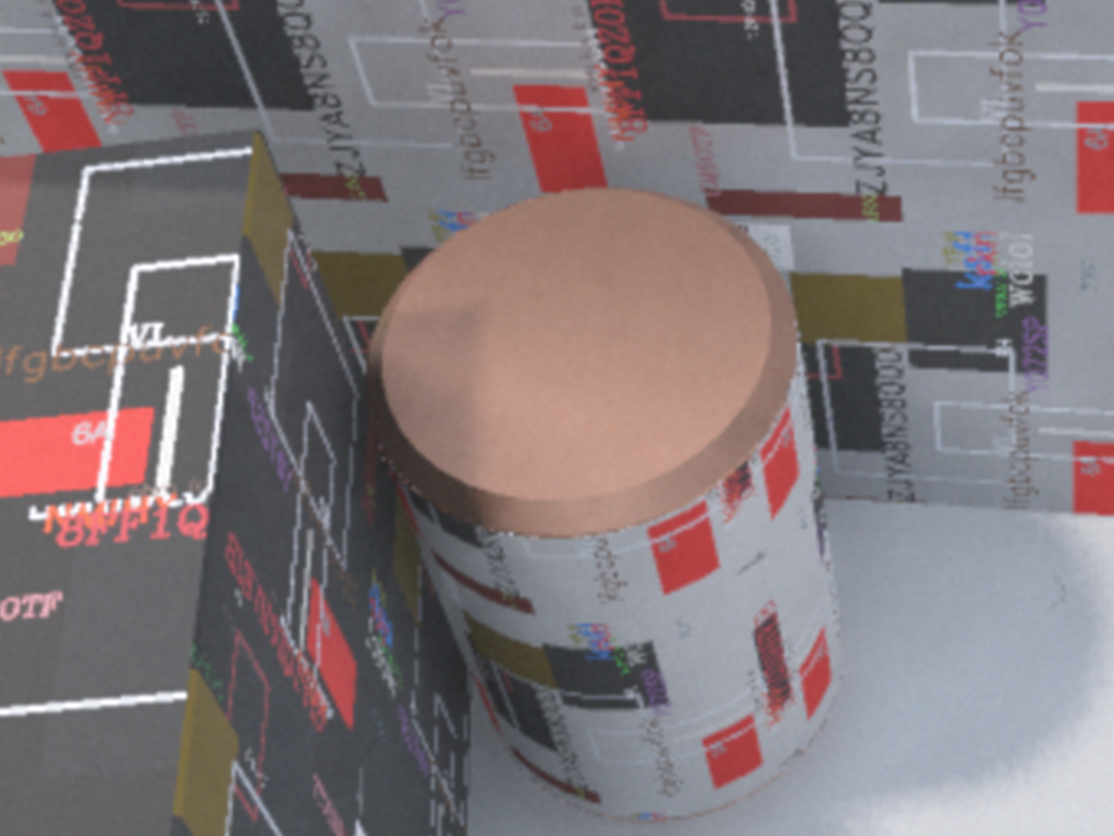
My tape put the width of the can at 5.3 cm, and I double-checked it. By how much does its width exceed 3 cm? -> 2.3 cm.
